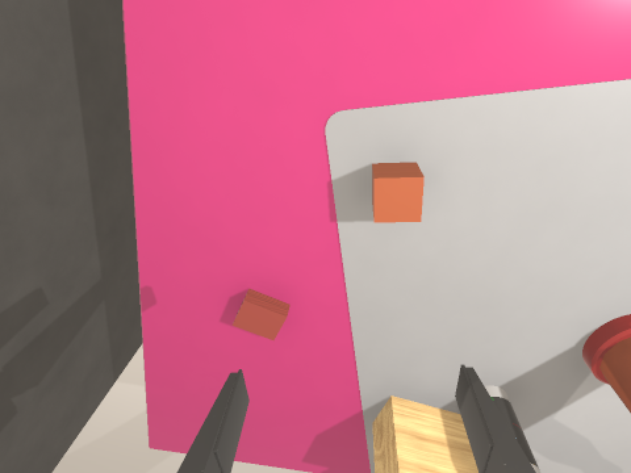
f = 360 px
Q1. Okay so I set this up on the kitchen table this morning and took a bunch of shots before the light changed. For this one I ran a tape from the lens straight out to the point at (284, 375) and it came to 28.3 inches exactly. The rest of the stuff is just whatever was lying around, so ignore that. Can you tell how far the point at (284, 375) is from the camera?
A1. 28.3 inches.

